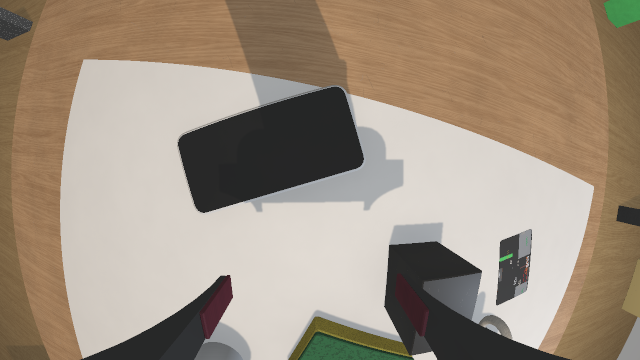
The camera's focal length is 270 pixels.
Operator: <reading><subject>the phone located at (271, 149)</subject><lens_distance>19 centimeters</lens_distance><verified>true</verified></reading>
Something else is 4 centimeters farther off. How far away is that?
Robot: 23 centimeters.
